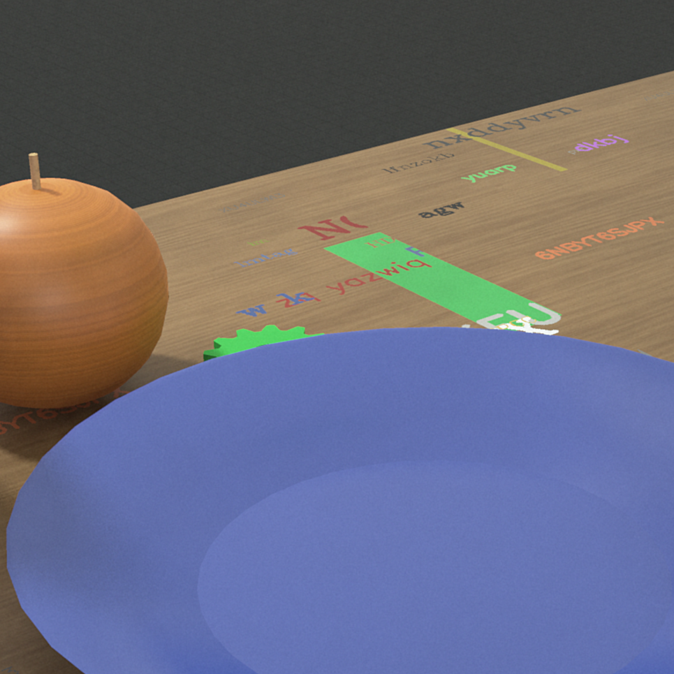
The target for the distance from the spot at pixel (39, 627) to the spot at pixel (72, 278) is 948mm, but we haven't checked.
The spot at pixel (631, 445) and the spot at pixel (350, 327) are 130mm apart.
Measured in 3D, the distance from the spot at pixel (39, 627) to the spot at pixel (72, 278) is 136mm.
